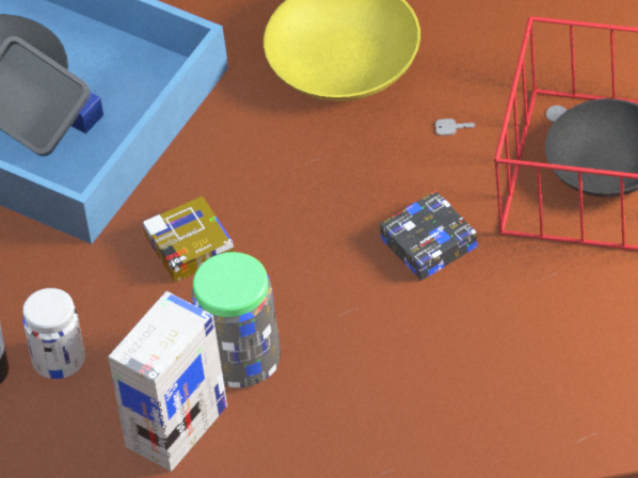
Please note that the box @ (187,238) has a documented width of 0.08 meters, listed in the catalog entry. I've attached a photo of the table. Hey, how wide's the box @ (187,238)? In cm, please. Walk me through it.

Physical size = 8.0 cm (your figure)
So the width is 8.0 cm.
